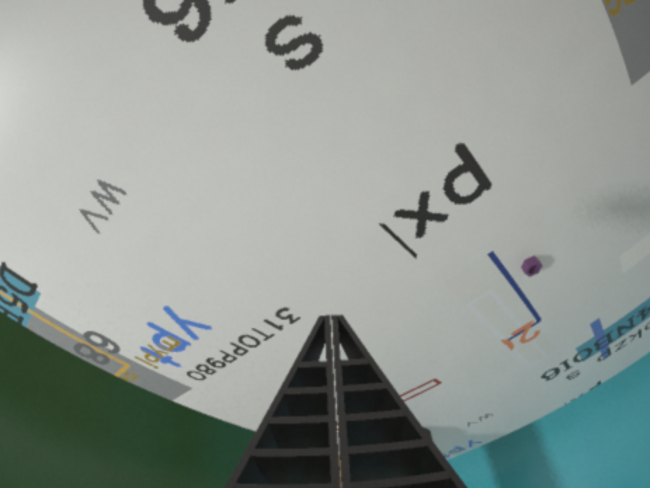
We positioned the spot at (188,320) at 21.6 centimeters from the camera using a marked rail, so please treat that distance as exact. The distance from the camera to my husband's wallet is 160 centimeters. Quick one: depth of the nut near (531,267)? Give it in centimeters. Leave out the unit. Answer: 20.1
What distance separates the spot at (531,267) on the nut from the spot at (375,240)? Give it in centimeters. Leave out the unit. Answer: 9.7
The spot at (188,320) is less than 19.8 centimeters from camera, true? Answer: No
